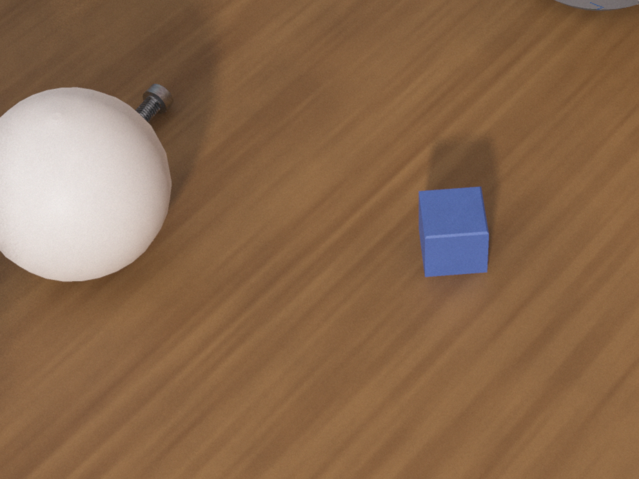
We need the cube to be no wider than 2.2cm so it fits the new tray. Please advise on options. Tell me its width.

2cm

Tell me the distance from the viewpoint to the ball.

43.9cm

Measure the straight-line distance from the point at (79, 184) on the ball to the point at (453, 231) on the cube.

10.8cm

